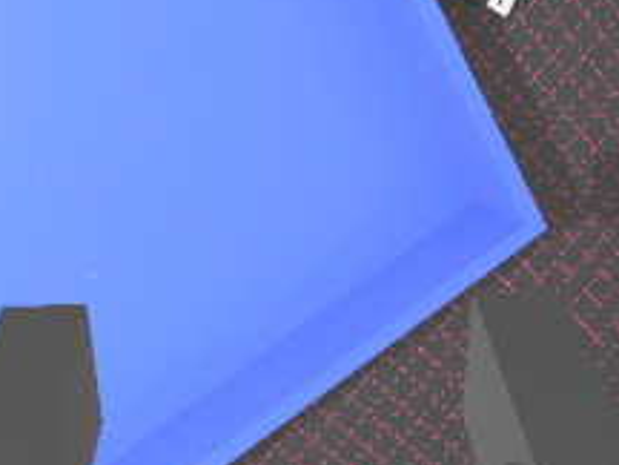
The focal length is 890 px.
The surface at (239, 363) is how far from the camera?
The distance from the camera to the surface at (239, 363) is 365 mm.
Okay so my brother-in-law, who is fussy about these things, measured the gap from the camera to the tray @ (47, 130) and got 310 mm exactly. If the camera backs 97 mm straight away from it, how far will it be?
Going by the figure you gave, it's 407 mm.
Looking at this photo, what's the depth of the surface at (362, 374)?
The surface at (362, 374) is at a depth of 385 mm.
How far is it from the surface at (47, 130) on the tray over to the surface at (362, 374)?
The segment joining the surface at (47, 130) on the tray and the surface at (362, 374) has a length of 167 mm.
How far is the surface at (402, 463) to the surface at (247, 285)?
Taking depth into account, the surface at (402, 463) and the surface at (247, 285) are 117 mm apart.
